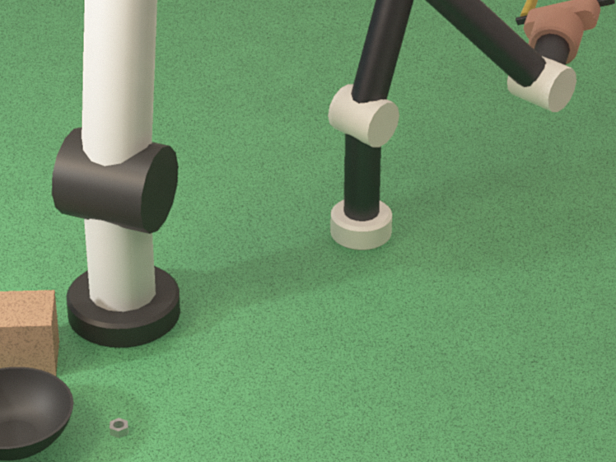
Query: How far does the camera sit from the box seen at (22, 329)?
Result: In camera coordinates, the box seen at (22, 329) has a depth of 7 feet.
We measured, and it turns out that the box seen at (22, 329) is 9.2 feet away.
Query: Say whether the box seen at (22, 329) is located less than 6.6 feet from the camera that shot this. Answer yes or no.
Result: no
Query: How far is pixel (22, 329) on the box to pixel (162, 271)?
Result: A string stretched from pixel (22, 329) on the box to pixel (162, 271) would measure 0.9 feet.
